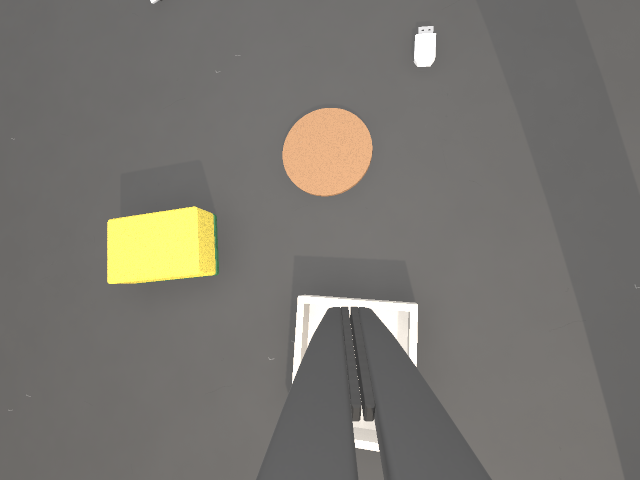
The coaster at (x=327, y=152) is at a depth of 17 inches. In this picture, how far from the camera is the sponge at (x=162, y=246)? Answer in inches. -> 16.2
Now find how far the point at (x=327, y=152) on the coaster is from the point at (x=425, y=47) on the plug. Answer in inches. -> 7.2
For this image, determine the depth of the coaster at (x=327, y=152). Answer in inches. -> 17
